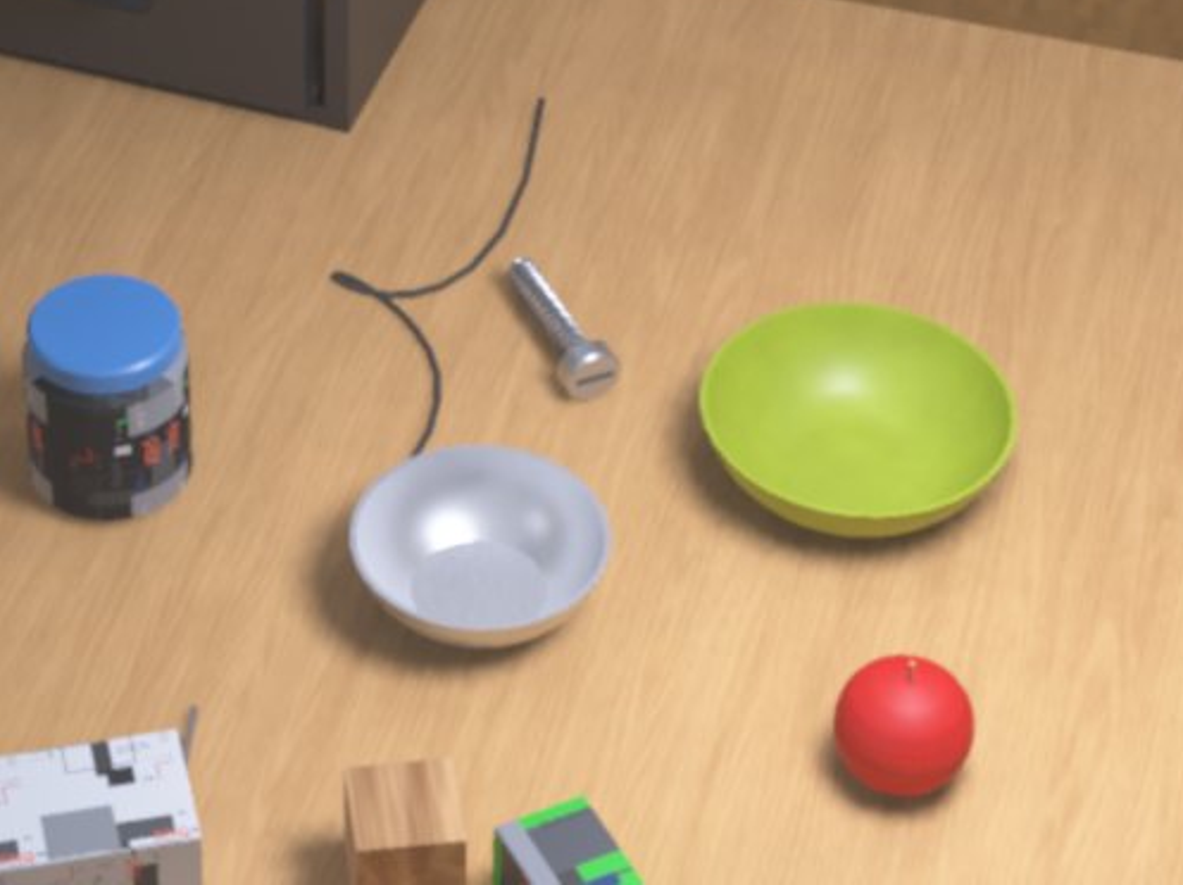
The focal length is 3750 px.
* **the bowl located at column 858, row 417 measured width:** 0.15 m
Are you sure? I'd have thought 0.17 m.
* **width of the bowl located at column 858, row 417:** 0.15 m
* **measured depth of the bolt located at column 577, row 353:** 1.85 m
